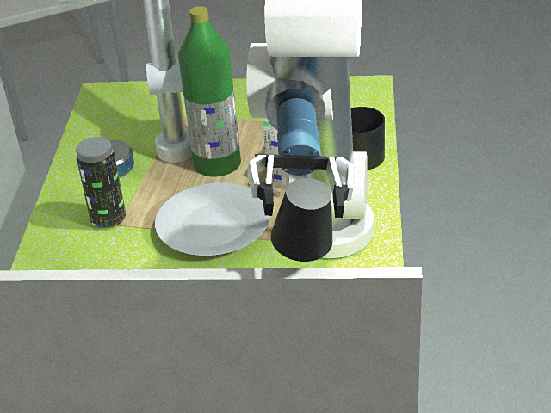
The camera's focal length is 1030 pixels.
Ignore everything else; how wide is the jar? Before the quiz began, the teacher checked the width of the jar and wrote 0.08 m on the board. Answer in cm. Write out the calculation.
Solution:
Physical size = 8.0 cm (as stated)
So the width is 8.0 cm.
